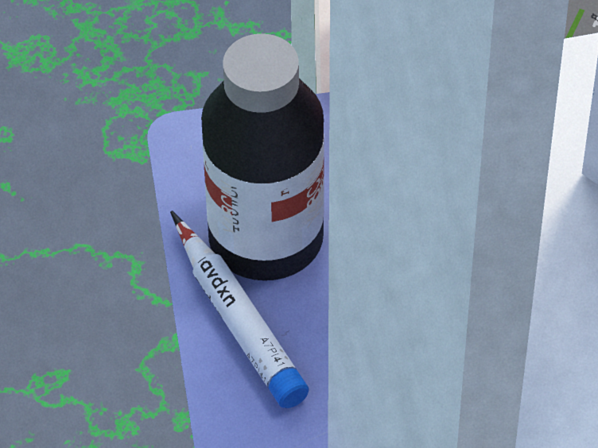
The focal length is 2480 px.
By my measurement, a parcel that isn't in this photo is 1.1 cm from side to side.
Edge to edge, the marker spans 1.4 cm.
